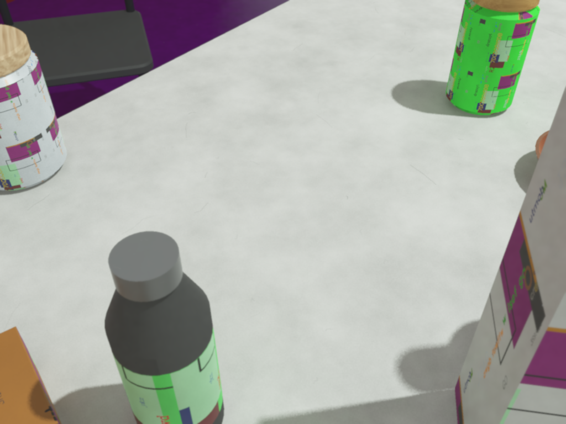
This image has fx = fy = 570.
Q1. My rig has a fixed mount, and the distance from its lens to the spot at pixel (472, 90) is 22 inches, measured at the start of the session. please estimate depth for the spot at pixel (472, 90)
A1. 22 inches

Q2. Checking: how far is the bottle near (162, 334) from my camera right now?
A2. approx. 9.9 inches

